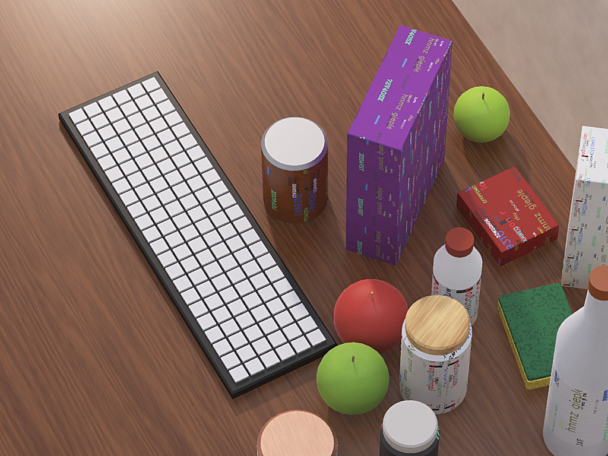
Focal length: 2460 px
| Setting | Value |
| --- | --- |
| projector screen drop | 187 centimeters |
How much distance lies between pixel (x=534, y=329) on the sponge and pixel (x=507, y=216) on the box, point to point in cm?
approx. 15 centimeters
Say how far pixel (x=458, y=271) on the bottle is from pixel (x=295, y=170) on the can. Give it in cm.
approx. 22 centimeters
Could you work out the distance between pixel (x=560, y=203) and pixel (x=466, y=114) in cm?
approx. 15 centimeters
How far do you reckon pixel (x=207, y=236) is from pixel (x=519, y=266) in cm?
approx. 35 centimeters
